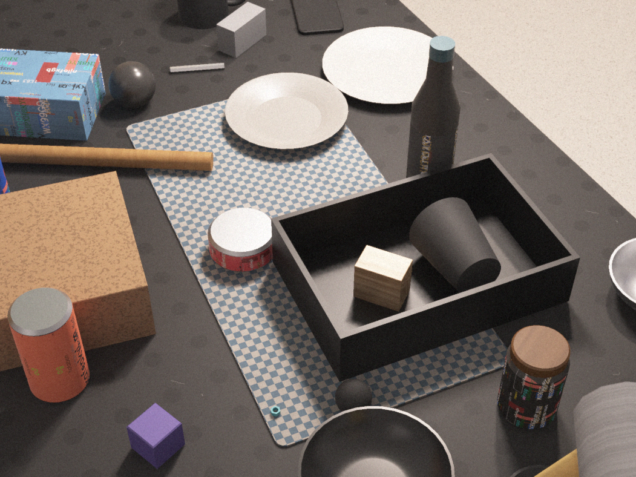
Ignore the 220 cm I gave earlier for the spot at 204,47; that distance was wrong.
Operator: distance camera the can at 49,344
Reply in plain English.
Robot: Somewhere near 105.6 cm.
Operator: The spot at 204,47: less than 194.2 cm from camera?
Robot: yes
